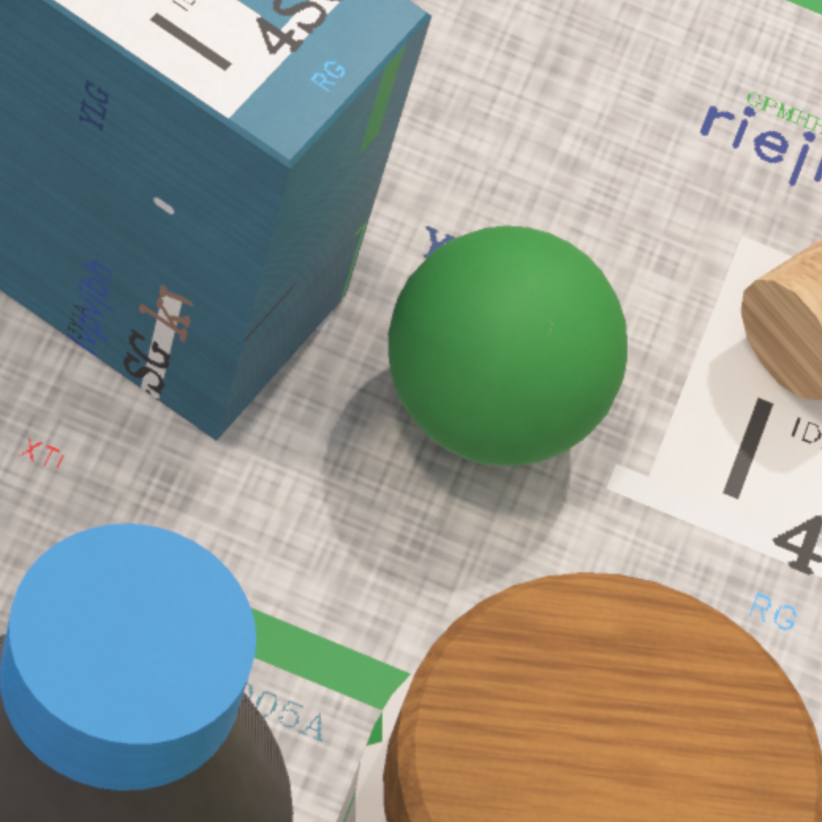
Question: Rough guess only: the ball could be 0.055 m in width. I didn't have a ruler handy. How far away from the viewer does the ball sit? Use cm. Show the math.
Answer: Physical size ≈ 4.1 cm
Endpoints: (389, 346), (626, 346)
Apparent size = 626 - 389 = 237 px
Focal length ≈ 3750 px
Depth = focal length * physical size / apparent size = 3750 * 4.1 / 237 = 64.9 cm
